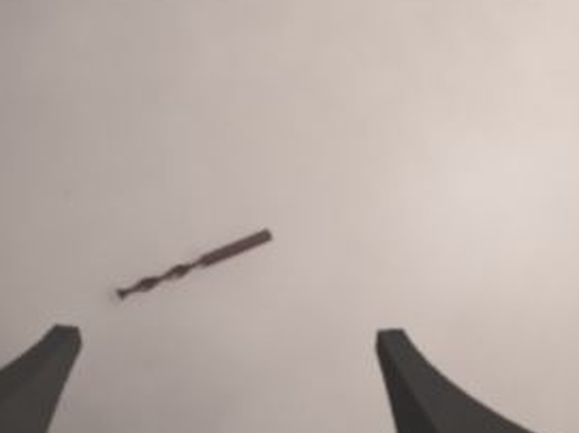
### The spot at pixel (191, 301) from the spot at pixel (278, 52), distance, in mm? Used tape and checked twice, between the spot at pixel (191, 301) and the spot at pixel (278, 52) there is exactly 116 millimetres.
116 millimetres

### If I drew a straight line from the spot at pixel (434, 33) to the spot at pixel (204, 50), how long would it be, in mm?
117 millimetres

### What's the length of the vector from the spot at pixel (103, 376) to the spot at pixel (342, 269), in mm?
105 millimetres

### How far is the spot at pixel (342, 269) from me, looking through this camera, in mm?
189 millimetres

